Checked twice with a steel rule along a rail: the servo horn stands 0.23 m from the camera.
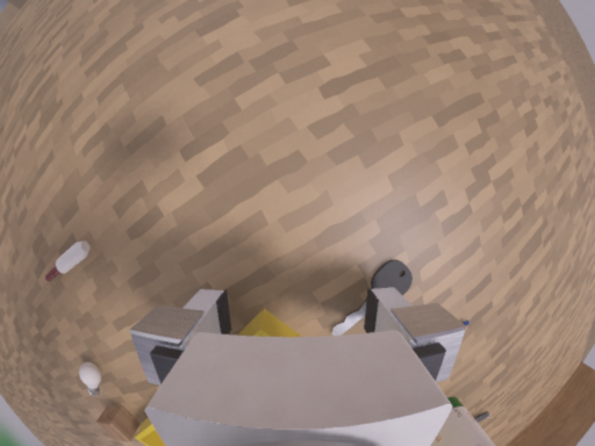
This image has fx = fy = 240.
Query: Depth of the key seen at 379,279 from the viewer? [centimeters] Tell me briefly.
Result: Estimated at 12.1 cm.
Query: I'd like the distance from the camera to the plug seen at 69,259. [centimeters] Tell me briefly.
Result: About 10.2 cm from the camera.
